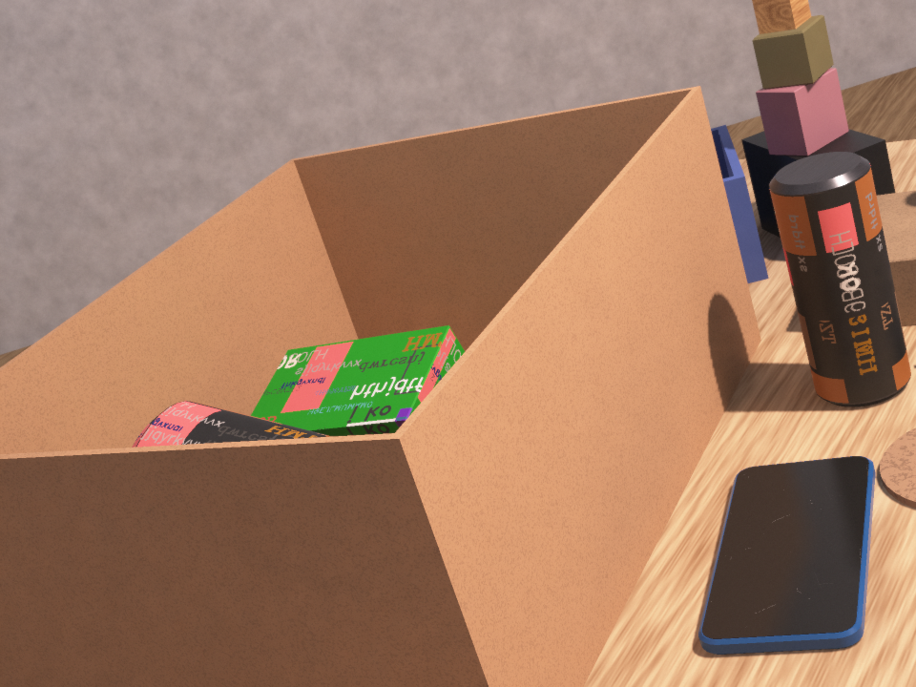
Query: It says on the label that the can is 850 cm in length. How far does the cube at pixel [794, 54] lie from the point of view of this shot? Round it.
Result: about 92 cm
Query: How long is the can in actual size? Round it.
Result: I think there's been a mix-up: it looks like 14 cm, not 850 cm.
